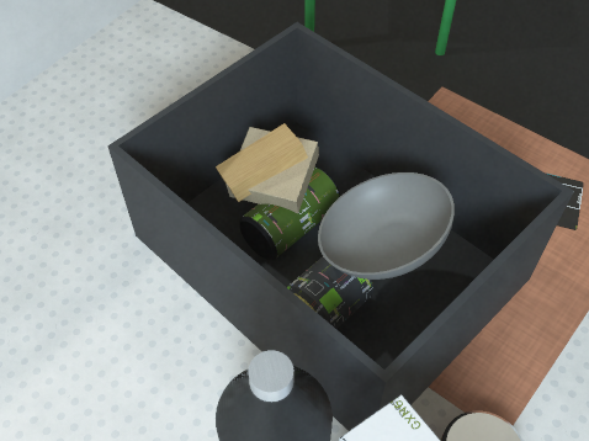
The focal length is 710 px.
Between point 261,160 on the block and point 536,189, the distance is 31cm.
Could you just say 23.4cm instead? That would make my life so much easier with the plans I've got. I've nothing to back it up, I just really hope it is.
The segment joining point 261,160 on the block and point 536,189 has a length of 31cm.
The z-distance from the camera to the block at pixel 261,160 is 84.1cm.
